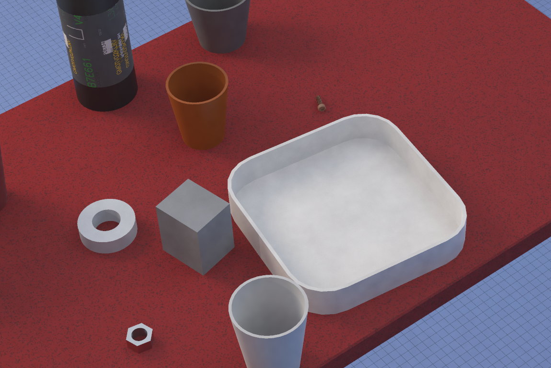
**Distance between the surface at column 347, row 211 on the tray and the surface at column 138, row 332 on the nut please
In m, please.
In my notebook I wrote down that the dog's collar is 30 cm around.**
0.28 m

